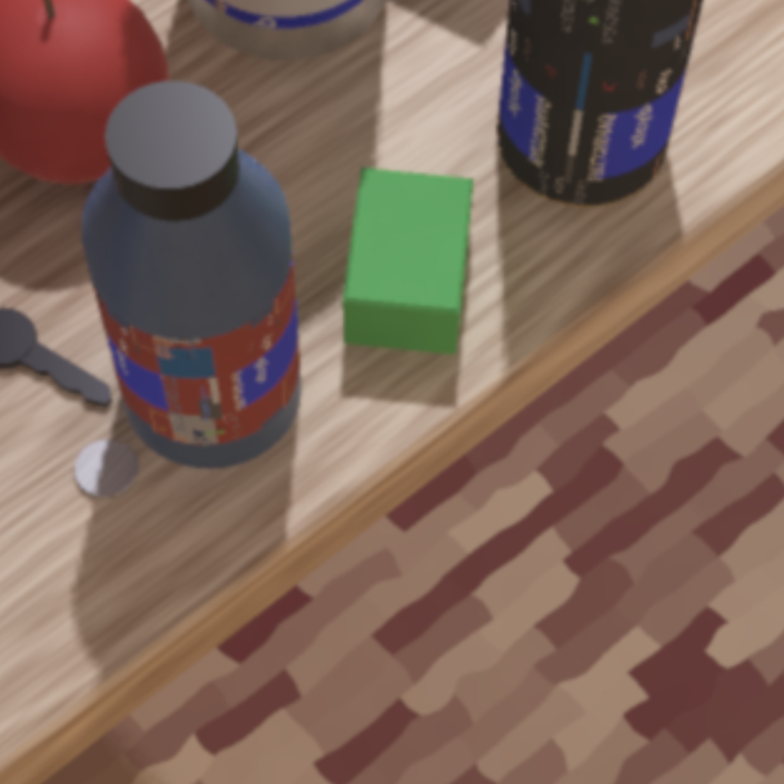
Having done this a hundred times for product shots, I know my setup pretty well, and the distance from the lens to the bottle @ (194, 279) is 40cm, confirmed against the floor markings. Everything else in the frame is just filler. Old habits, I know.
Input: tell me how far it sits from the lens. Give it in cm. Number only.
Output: 40
